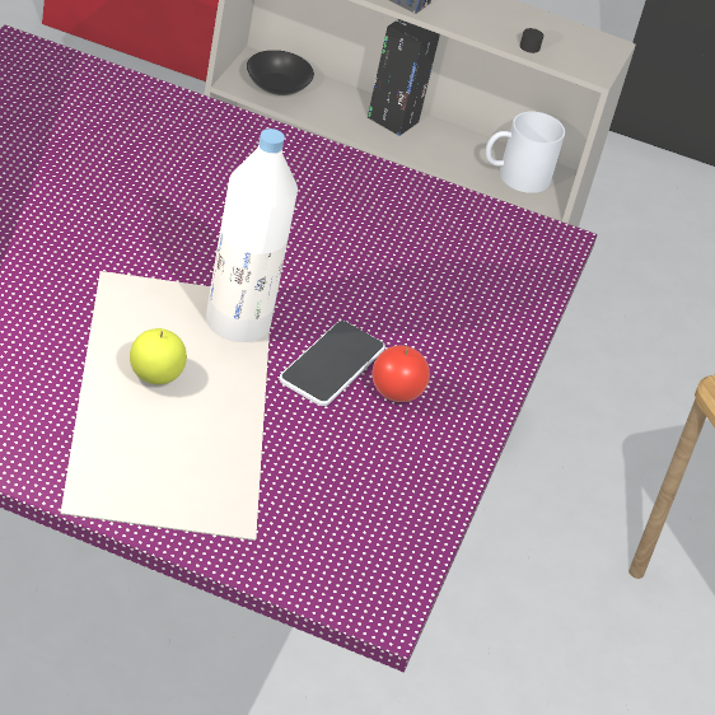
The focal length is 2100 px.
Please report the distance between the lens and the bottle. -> 2.67 m.
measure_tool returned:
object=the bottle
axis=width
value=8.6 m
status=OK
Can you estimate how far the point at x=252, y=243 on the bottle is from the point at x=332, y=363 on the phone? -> 0.21 m.
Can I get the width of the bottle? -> About 0.09 m, going by the photo. Is 8.6 m a typo?
